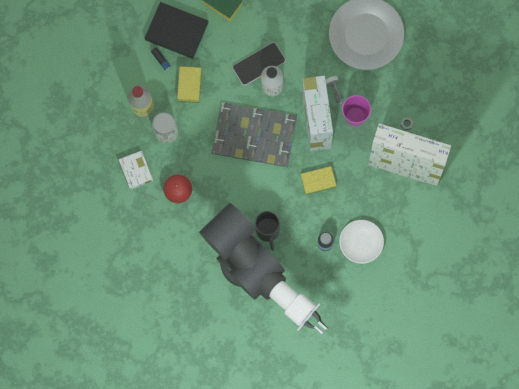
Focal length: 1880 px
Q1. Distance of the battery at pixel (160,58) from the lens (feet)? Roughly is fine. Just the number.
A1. 18

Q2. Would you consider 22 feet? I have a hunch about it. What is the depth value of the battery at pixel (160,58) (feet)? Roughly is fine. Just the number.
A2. 18

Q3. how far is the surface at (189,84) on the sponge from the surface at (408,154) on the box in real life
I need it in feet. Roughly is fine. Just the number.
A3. 2

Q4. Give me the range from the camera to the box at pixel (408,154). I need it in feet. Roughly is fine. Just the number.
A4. 16

